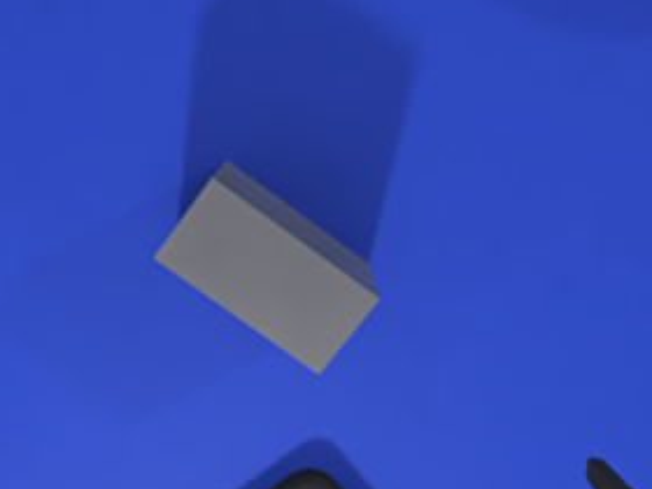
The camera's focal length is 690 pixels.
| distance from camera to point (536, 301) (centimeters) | 24.9 |
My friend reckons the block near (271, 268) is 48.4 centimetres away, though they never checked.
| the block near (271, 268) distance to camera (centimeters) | 20.4 |
